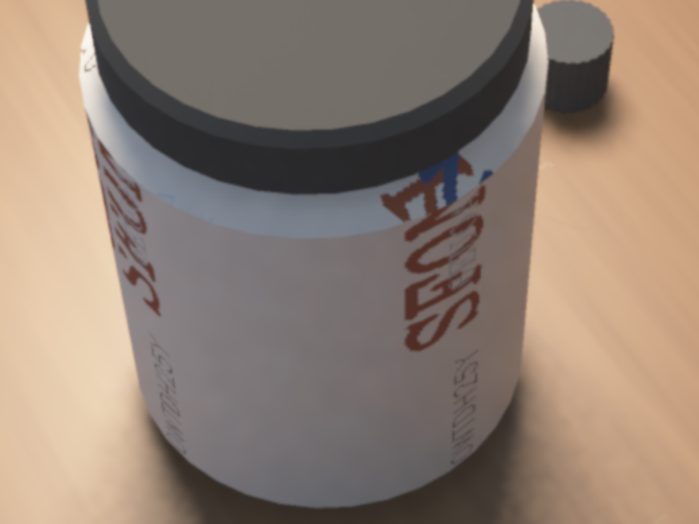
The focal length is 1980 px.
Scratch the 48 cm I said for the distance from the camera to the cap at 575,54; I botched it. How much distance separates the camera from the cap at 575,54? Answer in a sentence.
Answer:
That's 43.5 cm.
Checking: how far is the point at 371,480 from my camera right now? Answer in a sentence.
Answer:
The point at 371,480 sits about 37.3 cm away.
